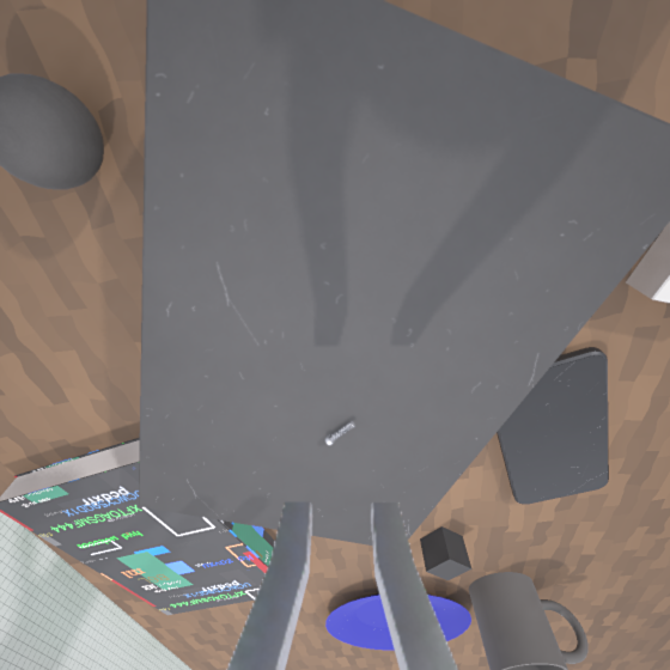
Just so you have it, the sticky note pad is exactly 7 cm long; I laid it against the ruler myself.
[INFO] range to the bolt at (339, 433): 18 cm
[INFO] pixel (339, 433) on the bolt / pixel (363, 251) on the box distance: 9 cm
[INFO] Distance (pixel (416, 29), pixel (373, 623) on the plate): 62 cm
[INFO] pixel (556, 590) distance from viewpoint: 44 cm
